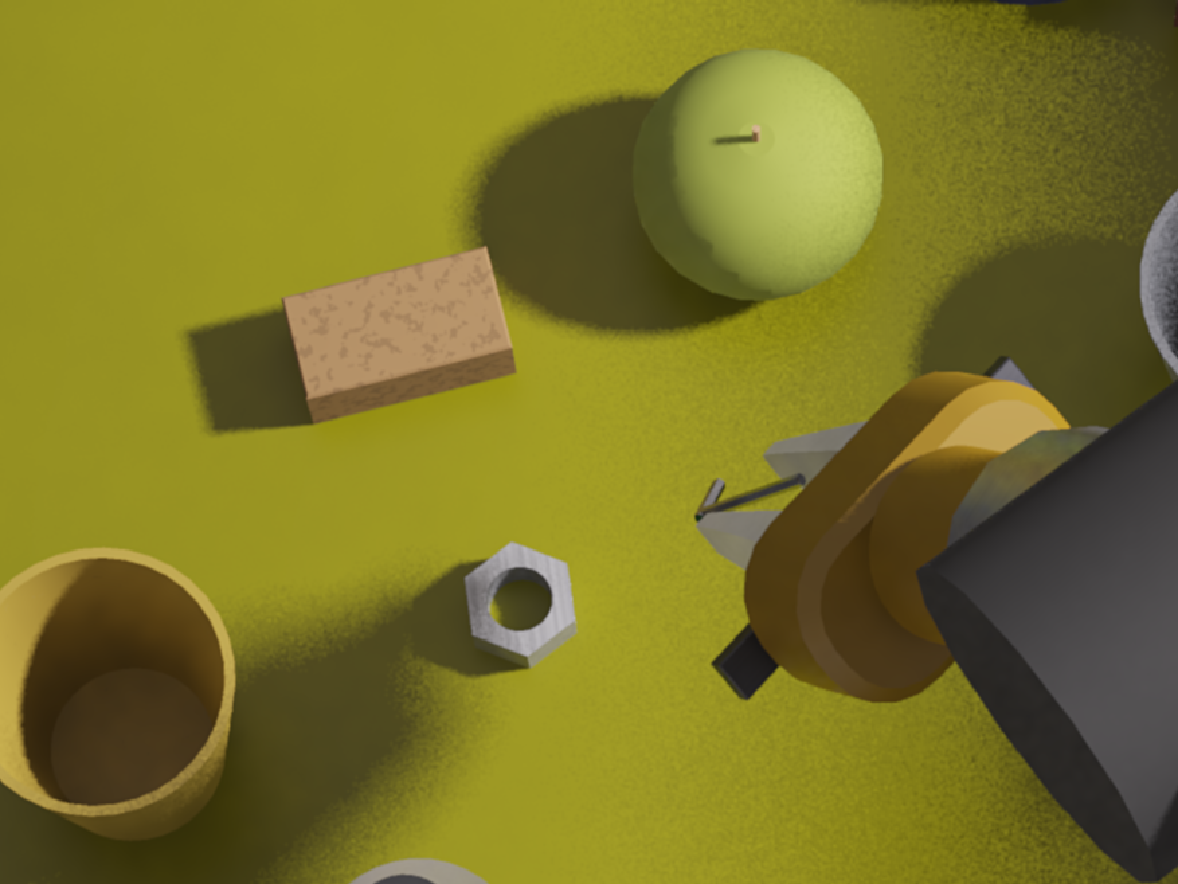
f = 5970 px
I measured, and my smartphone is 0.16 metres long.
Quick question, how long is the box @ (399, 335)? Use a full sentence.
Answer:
The true length of the box @ (399, 335), not its pixel size, is 0.07 metres.
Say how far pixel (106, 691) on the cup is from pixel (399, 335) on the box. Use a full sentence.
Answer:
Measured point to point, pixel (106, 691) on the cup and pixel (399, 335) on the box are 0.14 metres apart.
